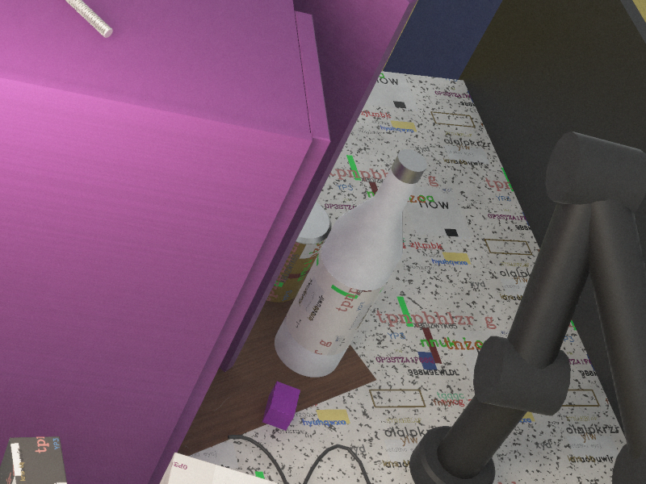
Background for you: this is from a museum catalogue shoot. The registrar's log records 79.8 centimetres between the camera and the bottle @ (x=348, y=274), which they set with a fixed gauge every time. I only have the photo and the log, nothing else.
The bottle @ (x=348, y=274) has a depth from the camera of 79.8 centimetres.
